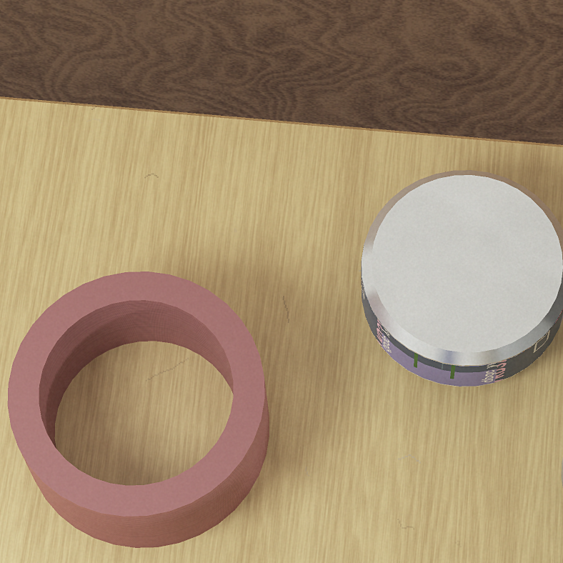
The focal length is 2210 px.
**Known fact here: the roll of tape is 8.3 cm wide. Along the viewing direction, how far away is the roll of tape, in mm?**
752 millimeters

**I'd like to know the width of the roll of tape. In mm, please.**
83 millimeters

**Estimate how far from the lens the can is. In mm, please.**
745 millimeters

